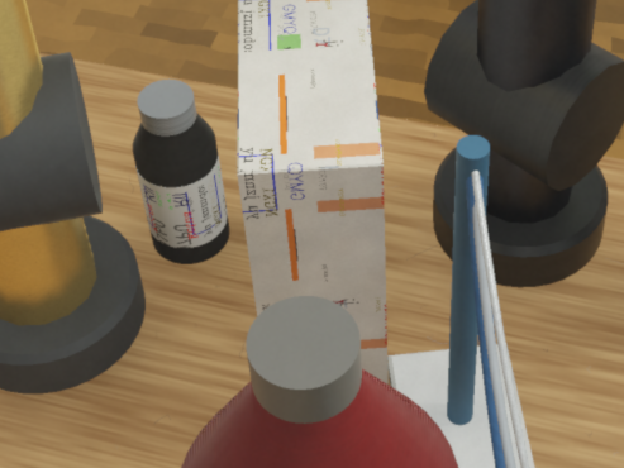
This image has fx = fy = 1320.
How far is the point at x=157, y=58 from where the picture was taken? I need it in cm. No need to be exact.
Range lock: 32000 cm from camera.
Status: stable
32000 cm can't be right. It looks like about 219 cm.
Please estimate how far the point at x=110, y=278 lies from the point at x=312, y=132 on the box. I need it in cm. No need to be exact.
21 cm
